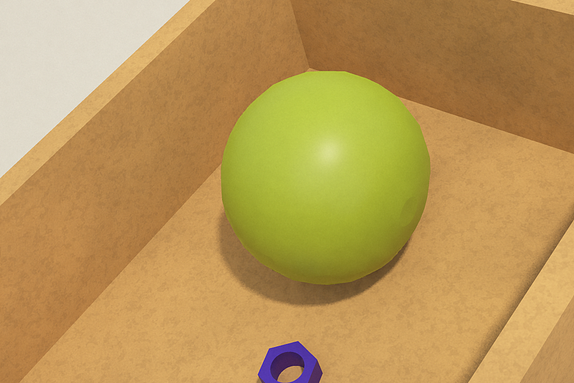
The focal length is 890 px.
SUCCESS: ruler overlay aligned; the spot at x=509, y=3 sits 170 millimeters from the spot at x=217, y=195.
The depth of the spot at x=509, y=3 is 369 millimeters.
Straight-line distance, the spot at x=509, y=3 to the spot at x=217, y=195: 170 millimeters.
